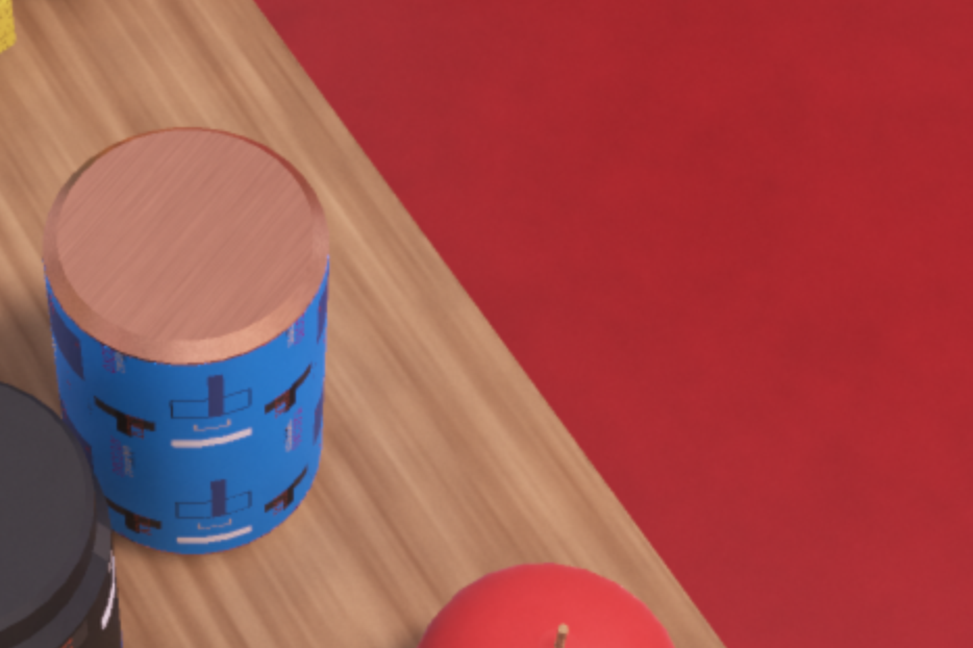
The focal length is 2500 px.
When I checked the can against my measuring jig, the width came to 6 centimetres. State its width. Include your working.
Actual size: about 6.0 cm (as stated)
No estimate is needed, so the answer is 6.0 cm.
